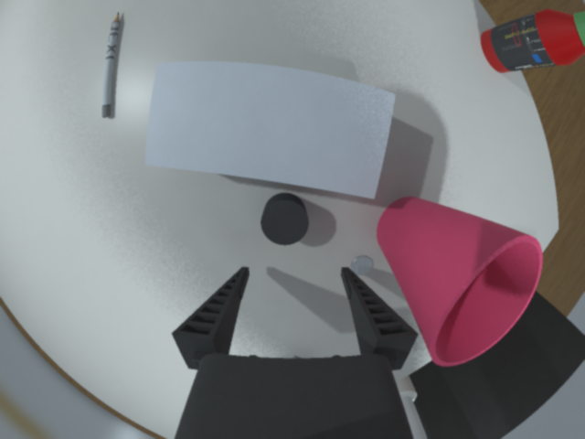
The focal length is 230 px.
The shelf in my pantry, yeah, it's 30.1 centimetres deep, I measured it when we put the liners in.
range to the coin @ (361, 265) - 18.7 centimetres
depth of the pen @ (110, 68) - 12 centimetres
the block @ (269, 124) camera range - 10.6 centimetres
